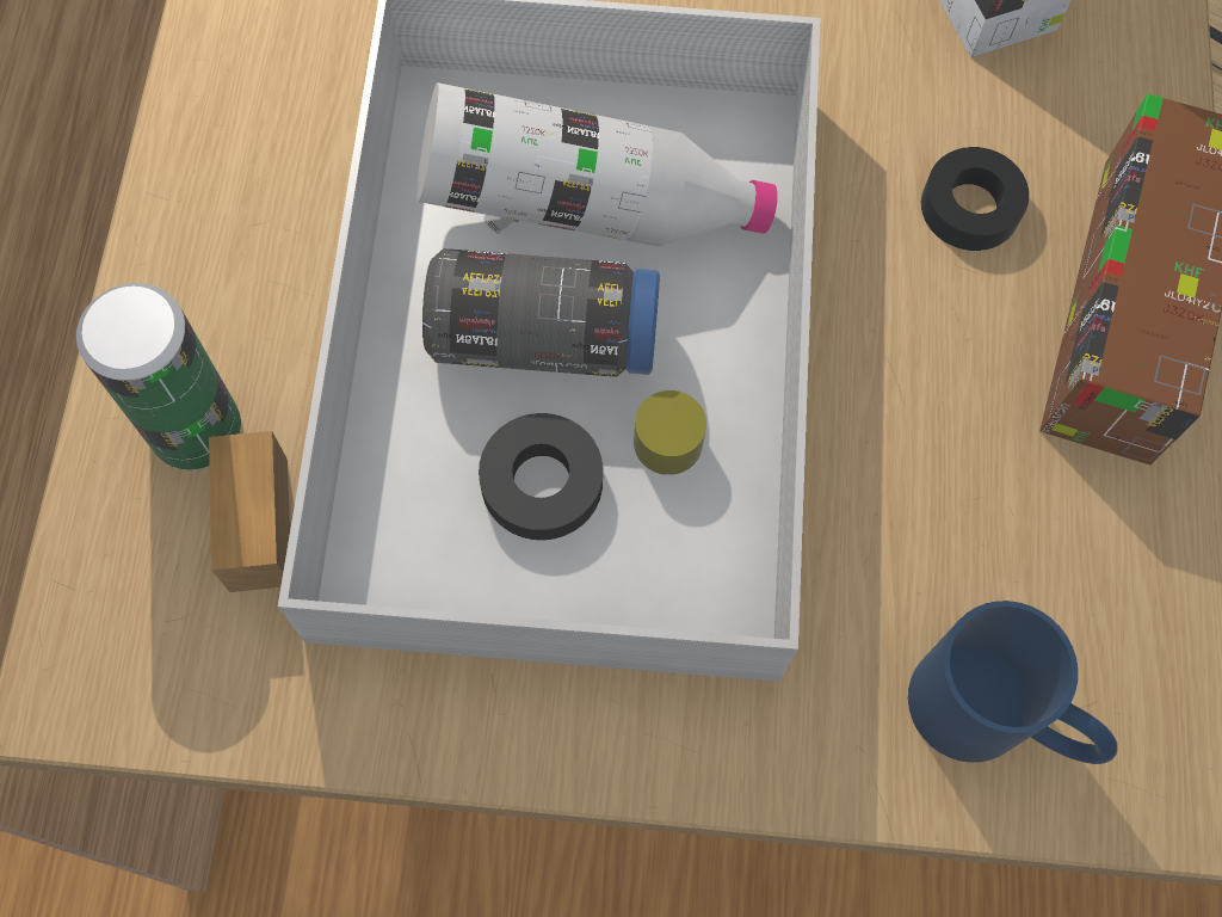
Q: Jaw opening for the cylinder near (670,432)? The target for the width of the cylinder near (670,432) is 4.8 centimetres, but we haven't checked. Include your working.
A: Depth ≈ 81.3 cm
Edges: (635, 432), (704, 432)
Size in pixels = 704 − 635 = 69 px
Focal length ≈ 1470 px
Real size = depth × size in pixels / focal length = 81.3 × 69 / 1470 = 3.8 cm
